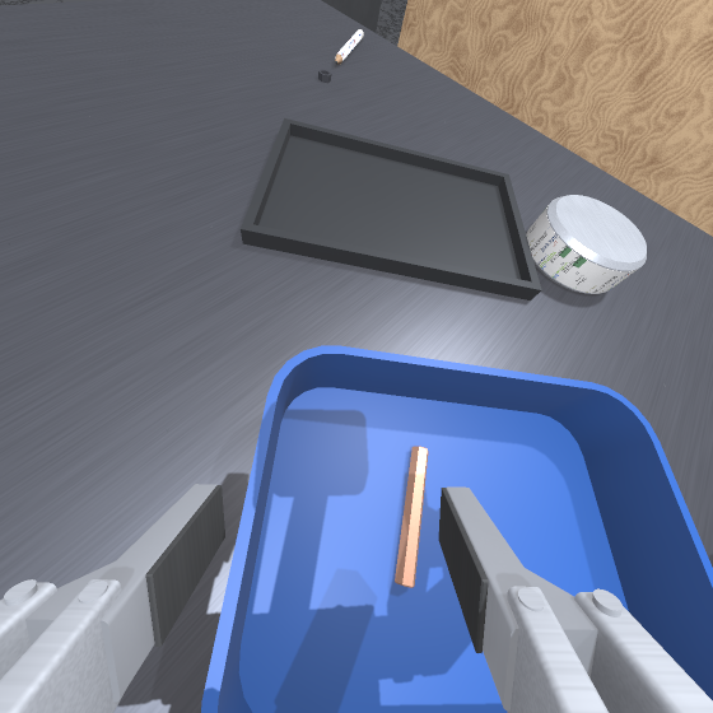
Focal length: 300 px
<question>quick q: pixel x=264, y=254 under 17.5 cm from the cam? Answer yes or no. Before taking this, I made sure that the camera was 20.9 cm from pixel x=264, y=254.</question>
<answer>no</answer>
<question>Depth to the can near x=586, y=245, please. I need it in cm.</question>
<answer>about 22.4 cm</answer>
